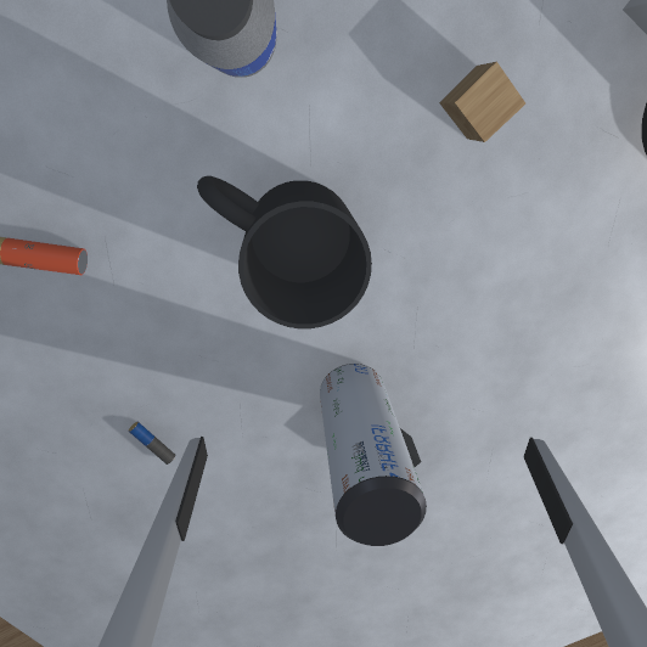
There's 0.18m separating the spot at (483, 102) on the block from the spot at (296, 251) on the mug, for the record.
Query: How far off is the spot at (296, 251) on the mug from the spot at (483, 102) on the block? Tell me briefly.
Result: The stated value is 0.18m.
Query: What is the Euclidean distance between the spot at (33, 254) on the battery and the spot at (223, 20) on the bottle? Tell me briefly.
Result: Straight line: 0.257m.
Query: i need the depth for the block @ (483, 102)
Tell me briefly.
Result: 0.333m from the camera.
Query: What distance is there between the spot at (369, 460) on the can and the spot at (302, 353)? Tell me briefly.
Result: 0.146m
